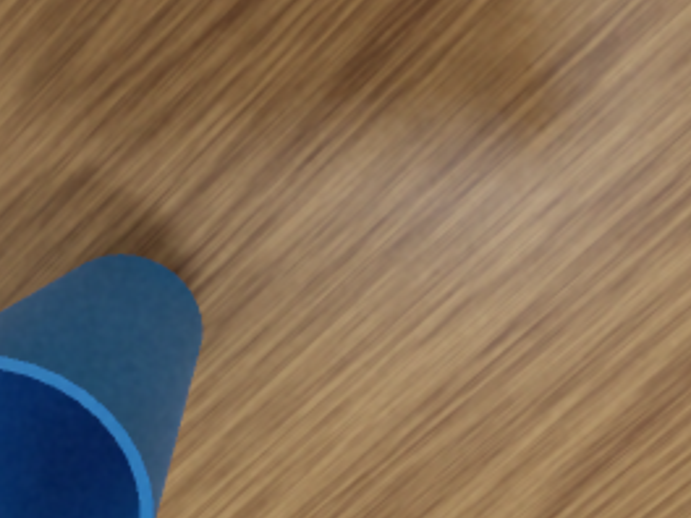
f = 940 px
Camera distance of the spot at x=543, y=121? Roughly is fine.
29 cm

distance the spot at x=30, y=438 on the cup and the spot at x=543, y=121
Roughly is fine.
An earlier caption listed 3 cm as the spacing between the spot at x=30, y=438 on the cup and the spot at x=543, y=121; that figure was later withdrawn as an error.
18 cm

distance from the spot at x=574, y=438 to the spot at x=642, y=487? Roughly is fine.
3 cm

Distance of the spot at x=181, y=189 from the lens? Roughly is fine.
31 cm

